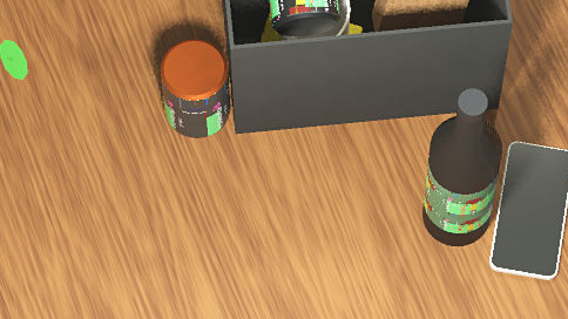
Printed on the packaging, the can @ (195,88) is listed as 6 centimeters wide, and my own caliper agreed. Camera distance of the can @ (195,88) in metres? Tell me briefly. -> The range from the camera to the can @ (195,88) is 2.21 meters.
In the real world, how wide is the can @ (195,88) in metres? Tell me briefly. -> The span of the can @ (195,88) from edge to edge is 0.06 meters.
